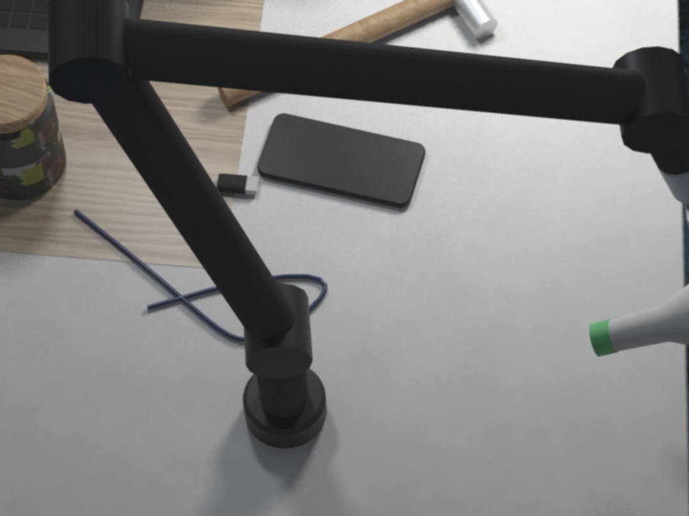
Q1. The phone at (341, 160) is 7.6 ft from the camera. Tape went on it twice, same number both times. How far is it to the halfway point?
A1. 3.8 ft

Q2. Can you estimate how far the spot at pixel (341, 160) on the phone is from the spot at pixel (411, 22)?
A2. 0.6 ft

